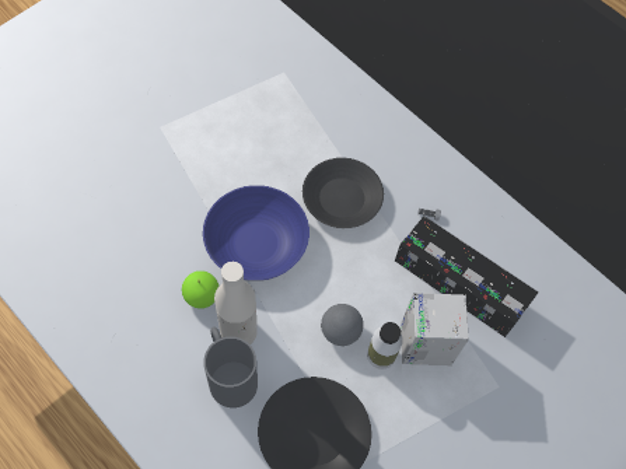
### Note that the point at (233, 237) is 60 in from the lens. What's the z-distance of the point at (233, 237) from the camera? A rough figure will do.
60 in.

